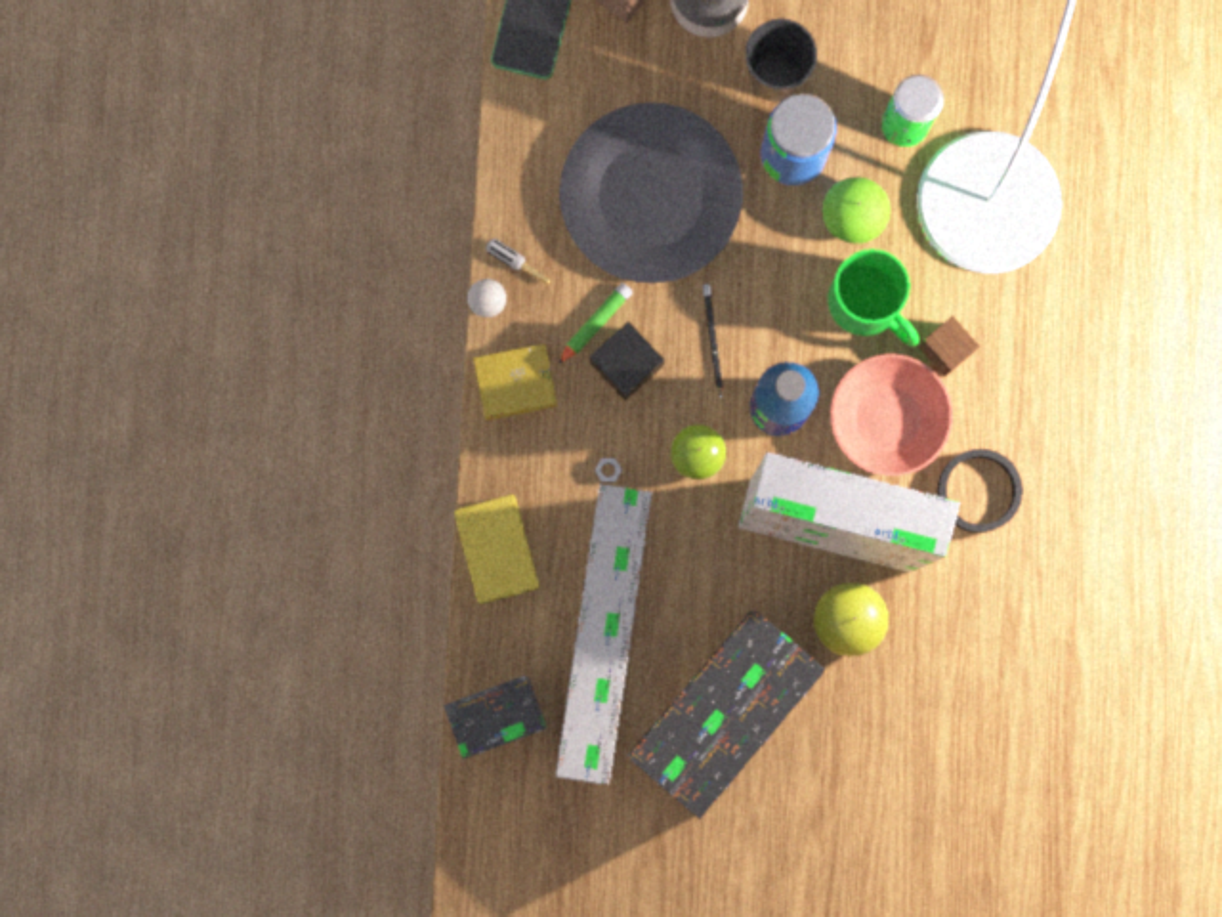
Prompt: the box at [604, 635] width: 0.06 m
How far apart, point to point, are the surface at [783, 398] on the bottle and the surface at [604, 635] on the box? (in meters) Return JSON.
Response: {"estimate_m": 0.36}

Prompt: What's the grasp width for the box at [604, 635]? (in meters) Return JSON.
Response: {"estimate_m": 0.06}

